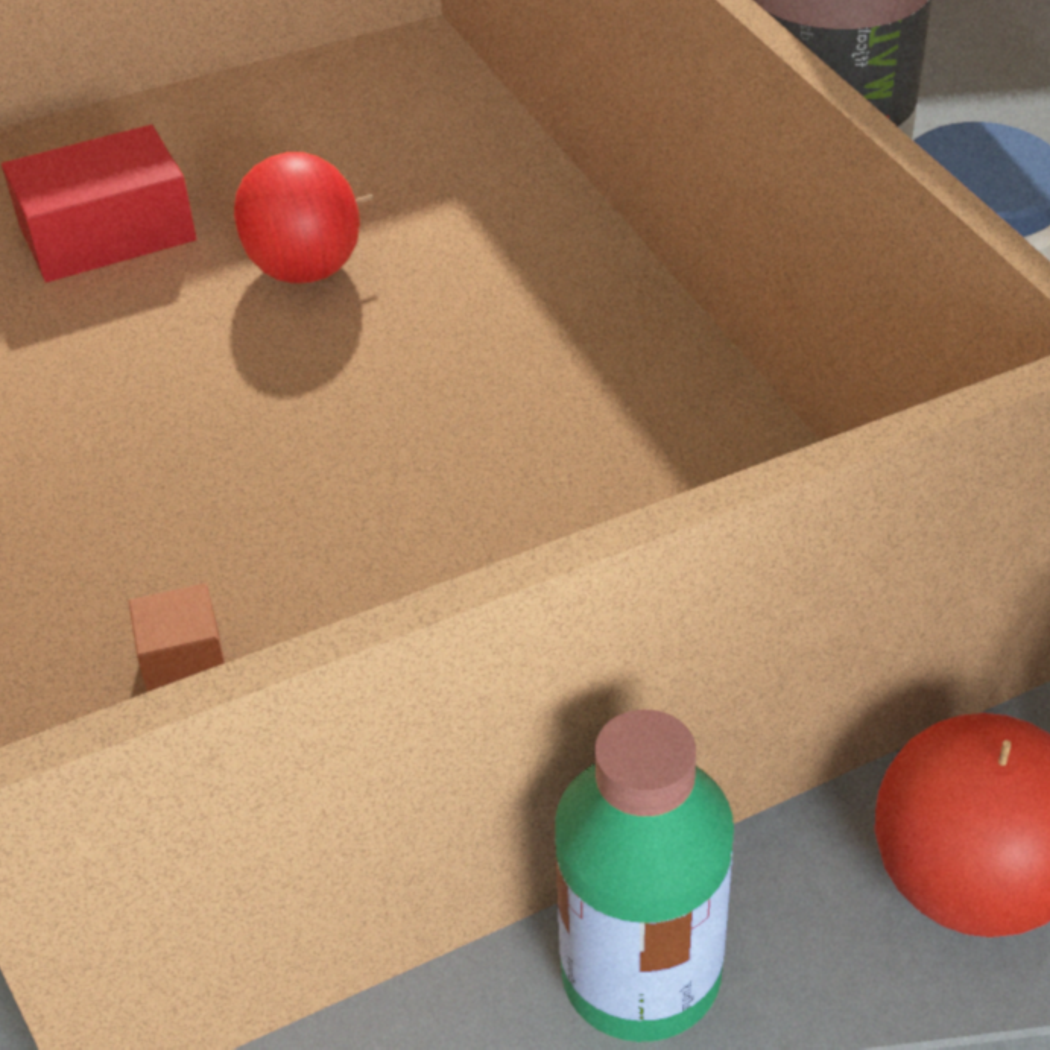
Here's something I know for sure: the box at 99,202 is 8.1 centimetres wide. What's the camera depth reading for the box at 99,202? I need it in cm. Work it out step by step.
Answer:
Real size = 8.1 cm (given)
Edge pixels: (19, 224), (183, 178)
Apparent size = sqrt((183 - 19)^2 + (224 - 178)^2) = 170 px
Focal length: about 1760 px
Depth = focal length * real size / apparent size = 1760 * 8.1 / 170 = 83.9 cm
